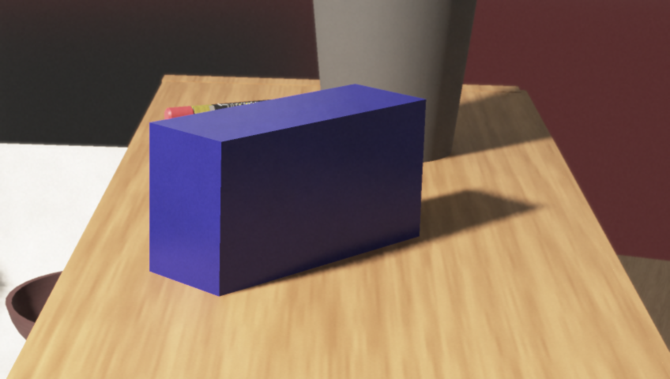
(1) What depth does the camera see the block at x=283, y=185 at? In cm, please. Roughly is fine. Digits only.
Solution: 54
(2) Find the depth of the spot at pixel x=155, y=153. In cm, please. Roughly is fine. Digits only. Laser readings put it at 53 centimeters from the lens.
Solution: 53
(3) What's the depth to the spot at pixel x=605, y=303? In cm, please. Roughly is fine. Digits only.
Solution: 53
